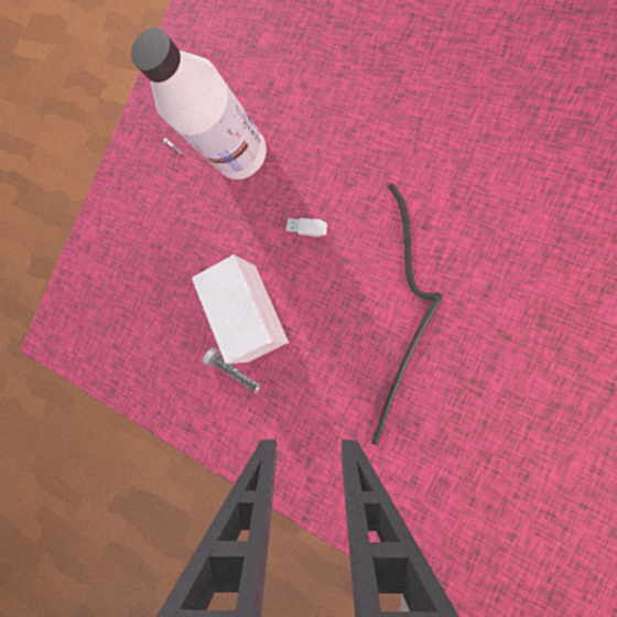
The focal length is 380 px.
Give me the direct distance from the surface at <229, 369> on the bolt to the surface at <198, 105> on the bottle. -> 22.1 cm.
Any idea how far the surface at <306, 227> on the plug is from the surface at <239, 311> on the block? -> 10.3 cm.
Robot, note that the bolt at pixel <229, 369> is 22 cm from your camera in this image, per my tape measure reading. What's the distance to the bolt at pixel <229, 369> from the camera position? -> 22 cm.
